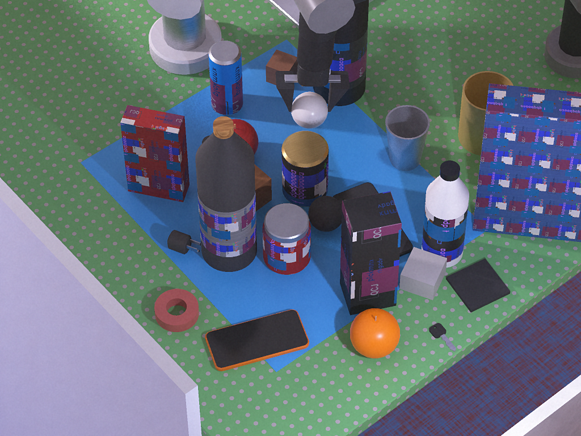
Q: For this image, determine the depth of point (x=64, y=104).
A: The camera is 338 centimetres from point (x=64, y=104).
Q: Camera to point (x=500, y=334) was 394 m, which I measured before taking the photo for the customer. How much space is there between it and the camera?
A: I think there's been a mix-up: it looks like 394 centimetres, not 394 m.
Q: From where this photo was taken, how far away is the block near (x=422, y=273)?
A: It's roughly 312 centimetres from the lens.
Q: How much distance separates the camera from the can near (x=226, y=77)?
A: That's 328 centimetres.
